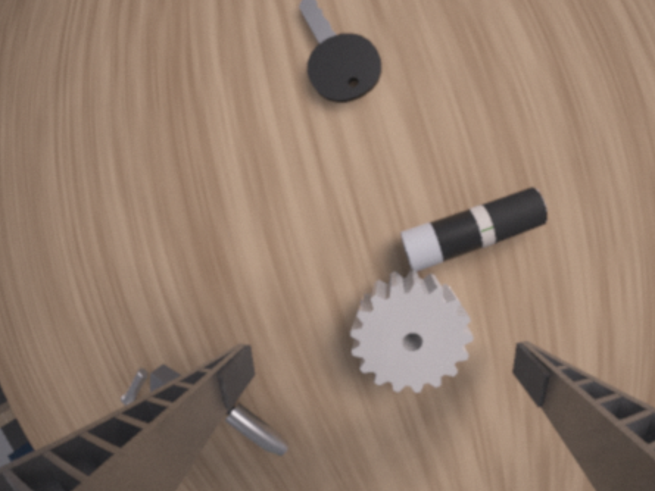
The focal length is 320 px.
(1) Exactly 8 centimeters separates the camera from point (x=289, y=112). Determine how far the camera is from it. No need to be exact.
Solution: 8 centimeters
